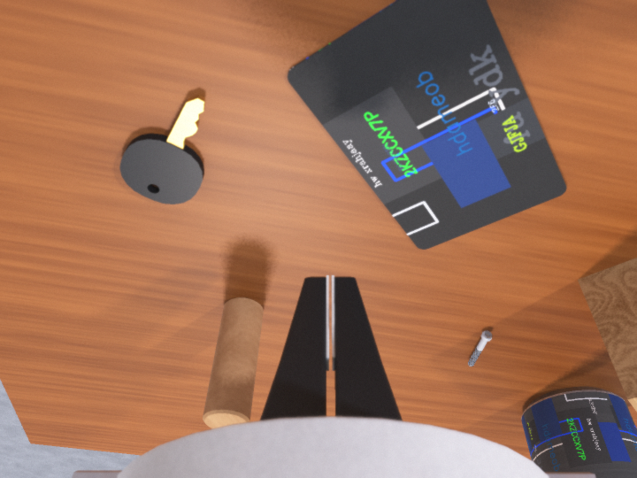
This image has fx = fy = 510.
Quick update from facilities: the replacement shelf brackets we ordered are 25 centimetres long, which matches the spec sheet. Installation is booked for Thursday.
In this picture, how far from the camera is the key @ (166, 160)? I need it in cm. 16.2
